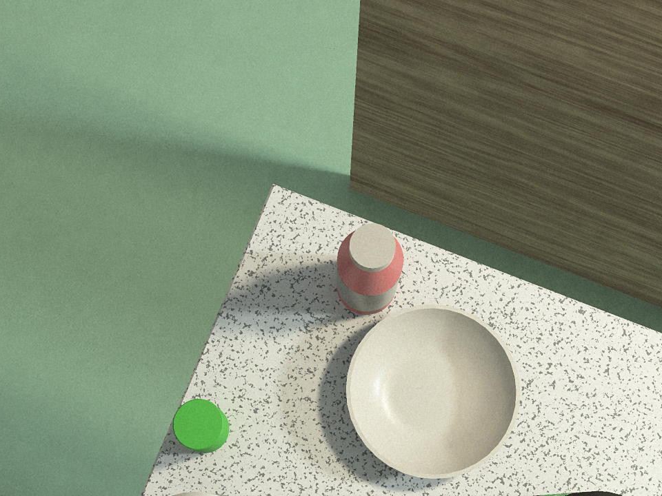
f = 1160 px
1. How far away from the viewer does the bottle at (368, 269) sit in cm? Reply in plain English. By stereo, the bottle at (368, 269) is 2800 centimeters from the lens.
About 75 centimeters, going by the photo. Is 2800 centimeters a typo?
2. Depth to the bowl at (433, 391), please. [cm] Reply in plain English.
About 86 centimeters from the camera.
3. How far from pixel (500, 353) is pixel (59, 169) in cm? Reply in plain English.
101 centimeters or so.
